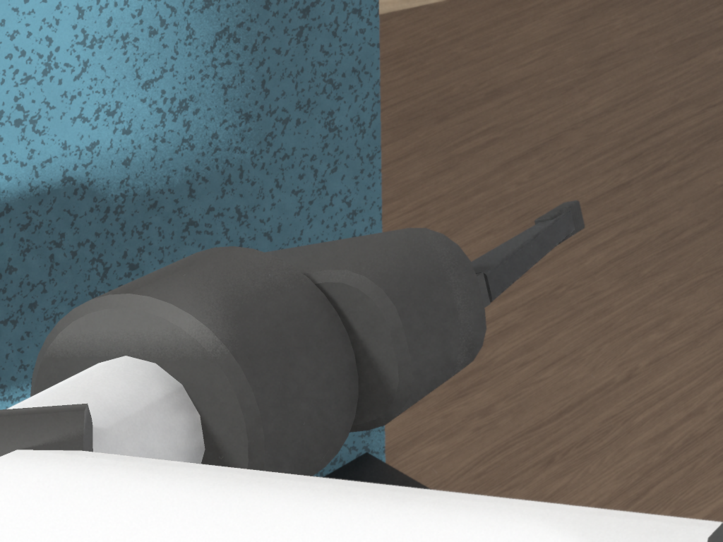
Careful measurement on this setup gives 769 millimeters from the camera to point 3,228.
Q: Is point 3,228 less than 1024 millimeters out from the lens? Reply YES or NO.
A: YES
